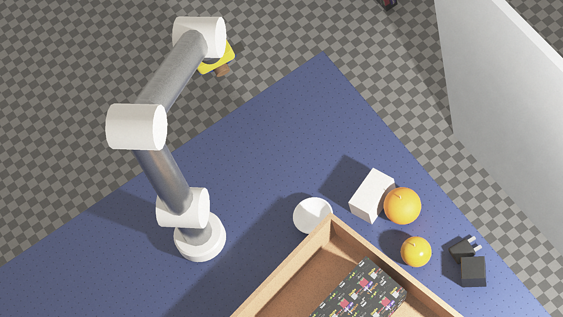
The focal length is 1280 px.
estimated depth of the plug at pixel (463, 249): 2.49 m.
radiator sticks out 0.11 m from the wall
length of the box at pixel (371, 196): 0.1 m.
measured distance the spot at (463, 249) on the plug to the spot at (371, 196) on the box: 0.21 m.
